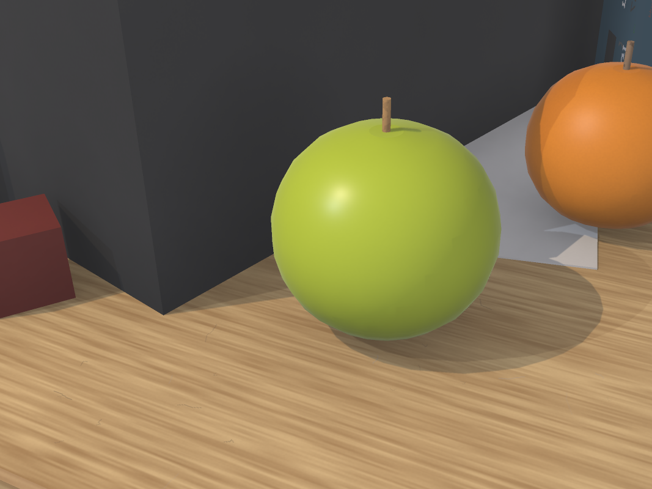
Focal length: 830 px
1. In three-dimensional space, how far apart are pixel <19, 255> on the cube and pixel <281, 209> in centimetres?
9.5 centimetres
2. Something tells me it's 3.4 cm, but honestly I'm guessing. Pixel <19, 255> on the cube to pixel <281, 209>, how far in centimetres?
9.5 centimetres
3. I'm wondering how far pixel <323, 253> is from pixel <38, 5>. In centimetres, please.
12.1 centimetres
